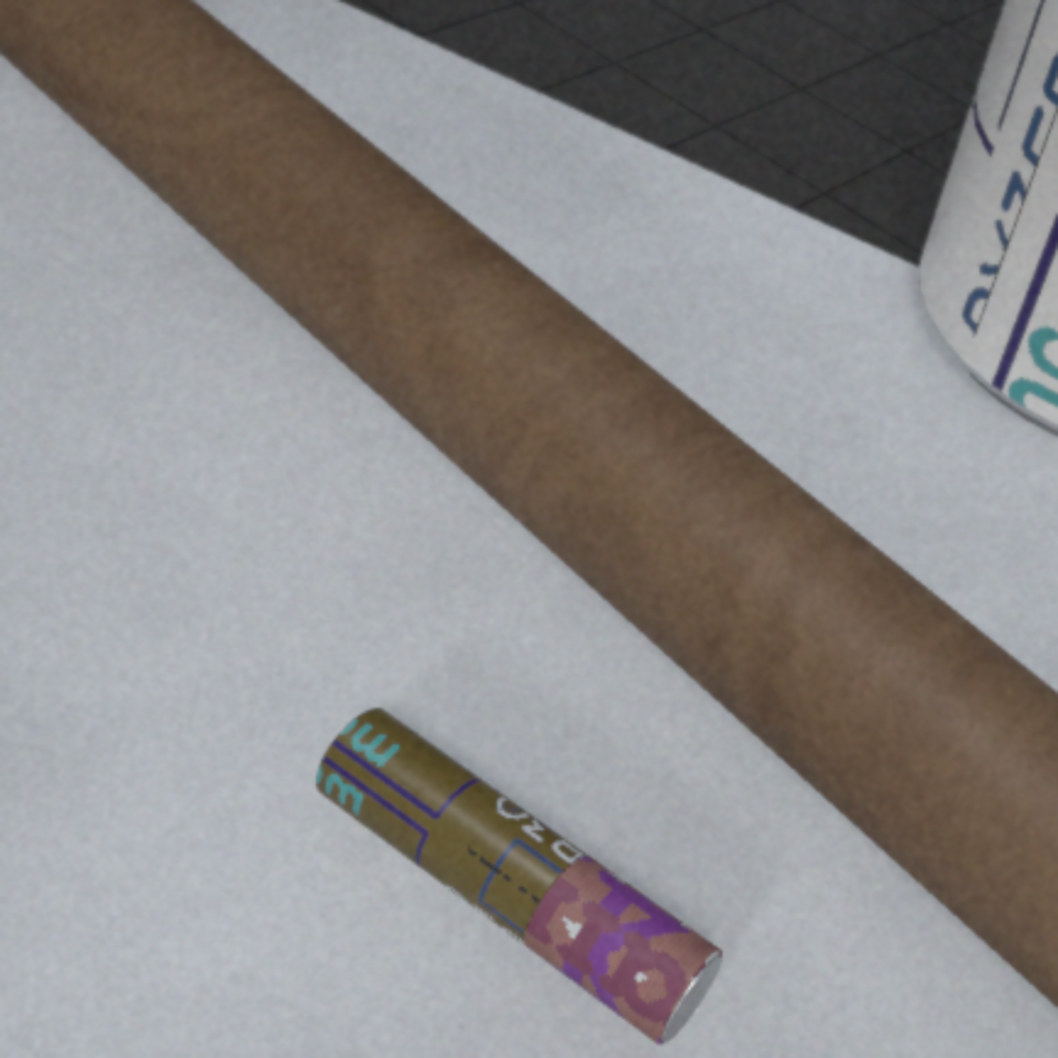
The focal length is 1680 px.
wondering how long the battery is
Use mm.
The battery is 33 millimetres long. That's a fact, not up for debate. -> Along its longest axis, the battery measures 33 millimetres.
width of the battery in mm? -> The span of the battery from edge to edge is 8 millimetres.
